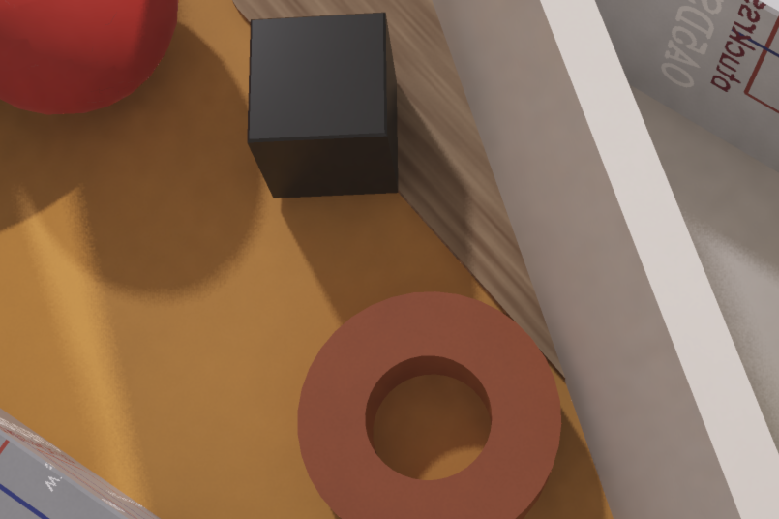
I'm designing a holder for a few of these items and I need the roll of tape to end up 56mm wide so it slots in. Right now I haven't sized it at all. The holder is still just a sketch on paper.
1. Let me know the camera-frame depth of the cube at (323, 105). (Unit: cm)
~27.1 cm
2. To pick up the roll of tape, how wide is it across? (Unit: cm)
~6.7 cm
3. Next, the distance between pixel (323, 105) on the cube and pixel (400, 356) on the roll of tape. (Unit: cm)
~6.7 cm
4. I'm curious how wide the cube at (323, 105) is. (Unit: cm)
~3.8 cm
